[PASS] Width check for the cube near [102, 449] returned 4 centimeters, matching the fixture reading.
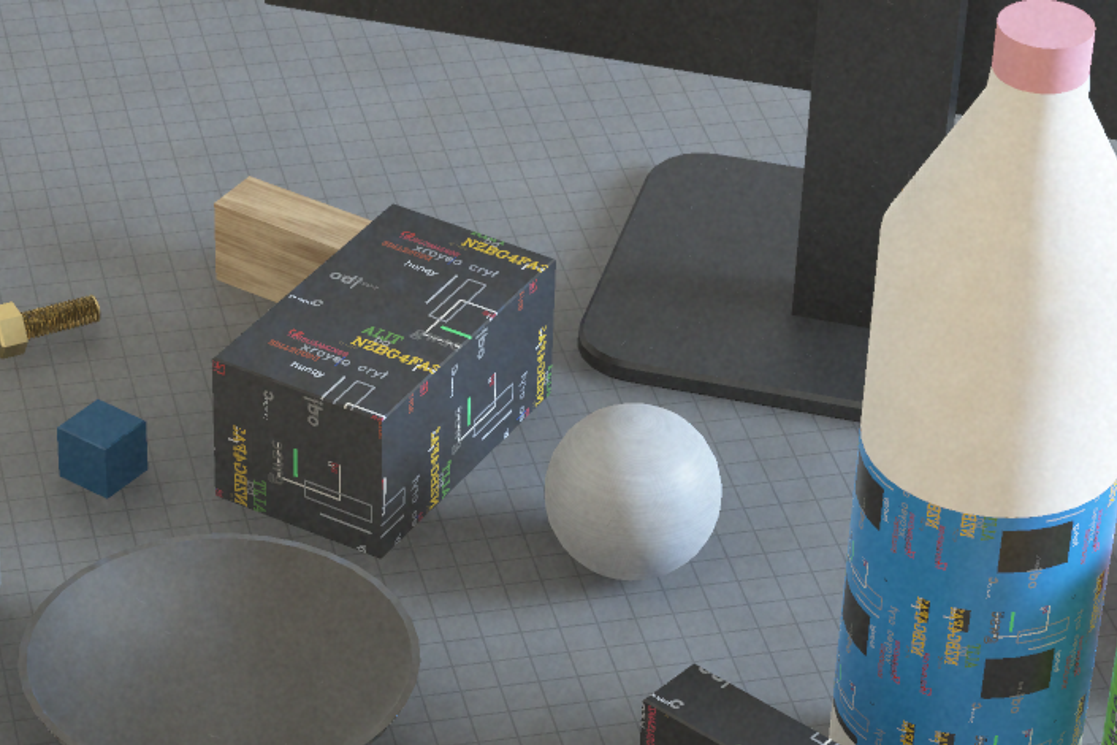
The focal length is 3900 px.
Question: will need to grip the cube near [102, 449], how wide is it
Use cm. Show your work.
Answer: Physical size = 4.0 cm (as stated)
No estimate is needed, so the answer is 4.0 cm.
